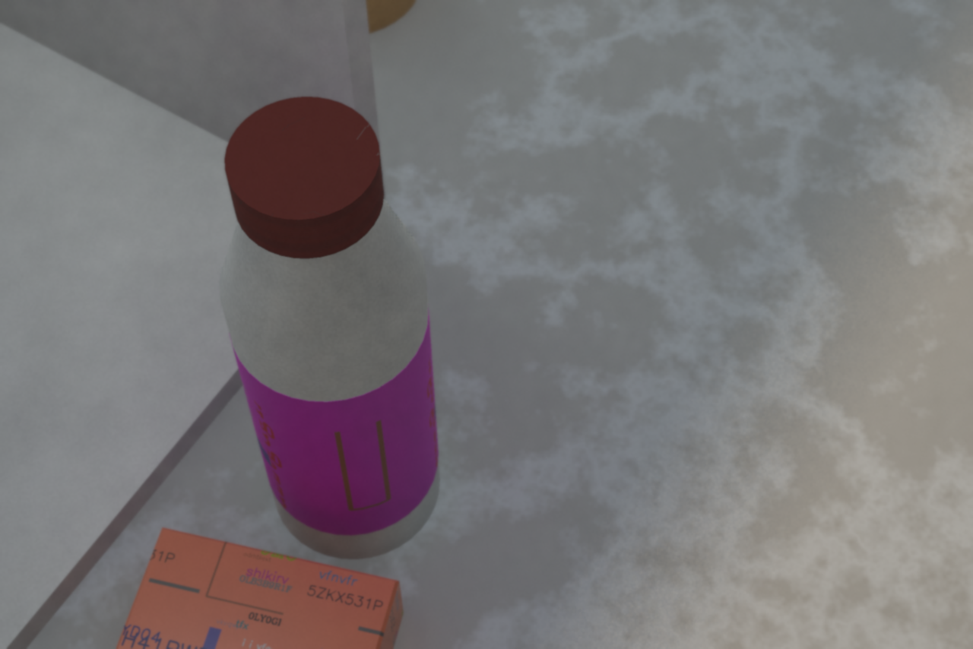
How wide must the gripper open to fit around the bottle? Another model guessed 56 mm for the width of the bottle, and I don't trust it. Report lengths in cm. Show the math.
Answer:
Distance from the camera: about 34.4 cm
Endpoints: (234, 352), (427, 302)
Apparent span = sqrt((427 - 234)^2 + (352 - 302)^2) = 199 px
Focal length: about 1610 px
Physical span = distance from the camera * apparent span / focal length = 34.4 * 199 / 1610 = 4.3 cm
